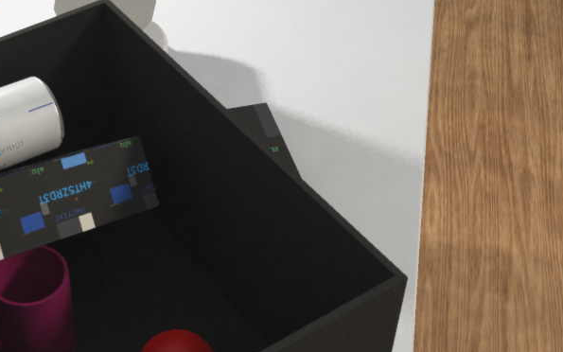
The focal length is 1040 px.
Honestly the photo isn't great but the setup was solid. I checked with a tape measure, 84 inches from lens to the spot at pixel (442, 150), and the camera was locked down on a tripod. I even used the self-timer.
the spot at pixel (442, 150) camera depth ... 84 inches
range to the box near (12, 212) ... 31.8 inches
